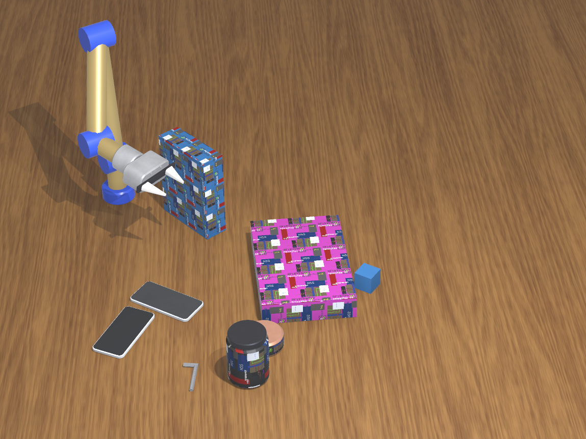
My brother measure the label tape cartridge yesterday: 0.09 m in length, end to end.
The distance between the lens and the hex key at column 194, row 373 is 2.85 m.
